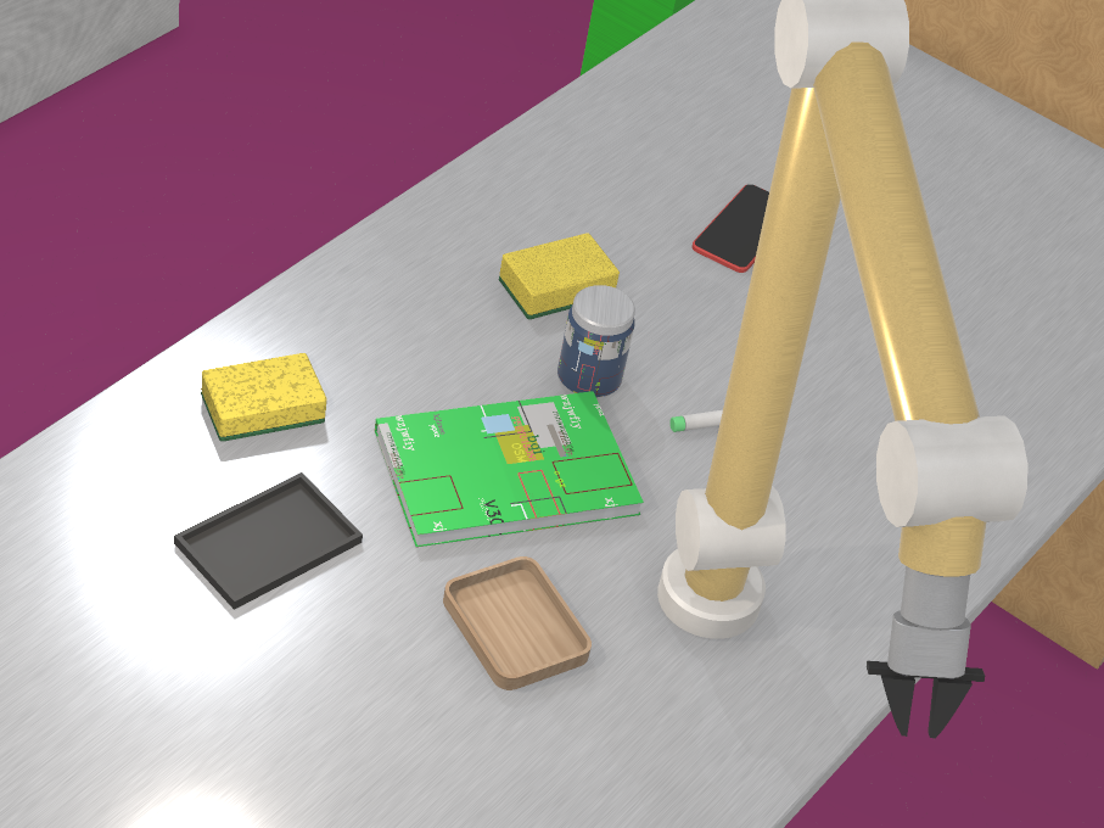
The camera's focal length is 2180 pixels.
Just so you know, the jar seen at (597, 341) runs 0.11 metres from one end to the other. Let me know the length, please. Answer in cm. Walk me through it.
True span = 11.0 cm (from the question)
So the length is 11.0 cm.
